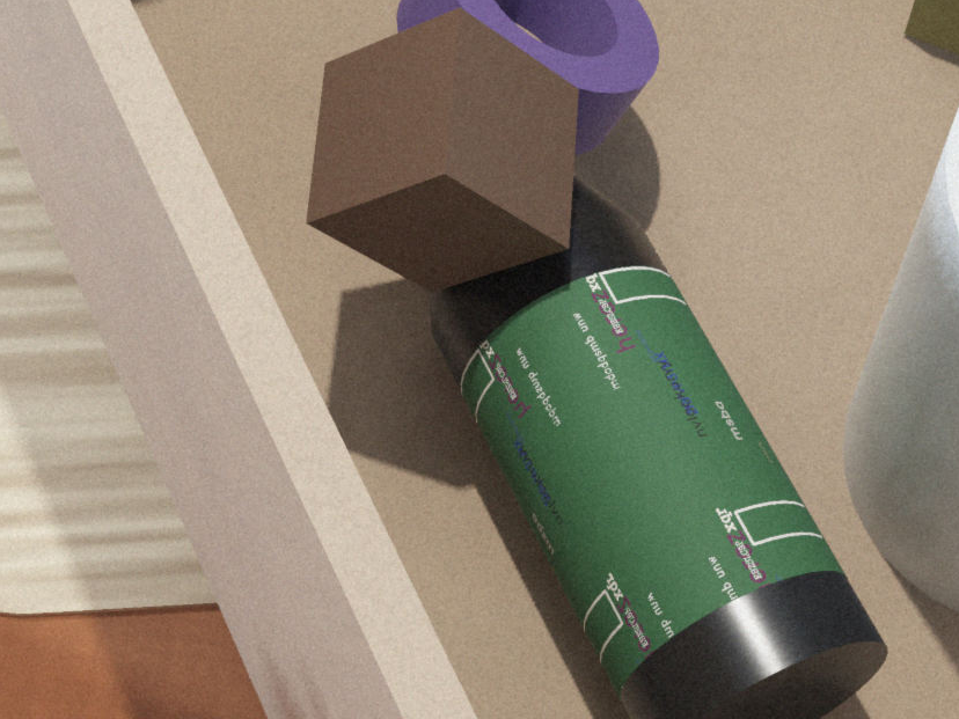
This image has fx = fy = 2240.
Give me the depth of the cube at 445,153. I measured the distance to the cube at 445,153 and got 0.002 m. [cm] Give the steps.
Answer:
0.002 m can't be right, so I'll go by the picture.
True size: about 4.9 cm
Edges: (317, 141), (573, 157)
Size in the image = sqrt((573 - 317)^2 + (157 - 141)^2) = 256 px
Distance = focal length * true size / size in the image = 2240 * 4.9 / 256 = 42.9 cm
